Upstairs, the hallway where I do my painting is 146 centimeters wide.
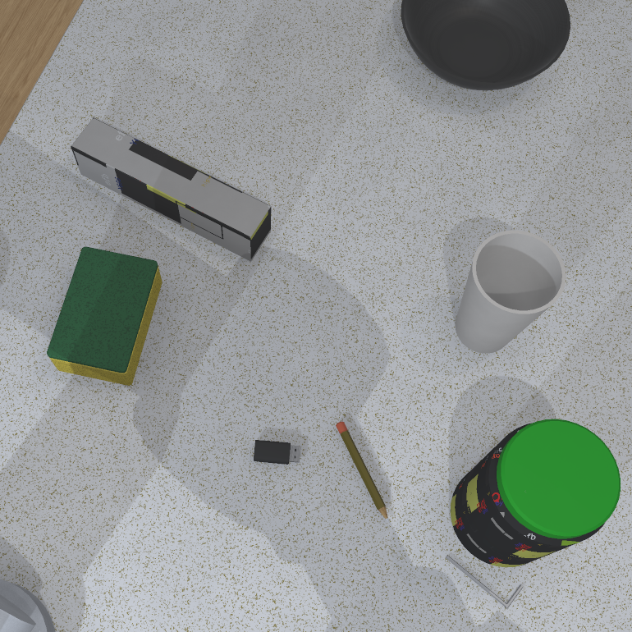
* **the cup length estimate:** 11 centimeters
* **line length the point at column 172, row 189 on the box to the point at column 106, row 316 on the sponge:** 13 centimeters
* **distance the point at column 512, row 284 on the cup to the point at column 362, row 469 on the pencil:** 21 centimeters
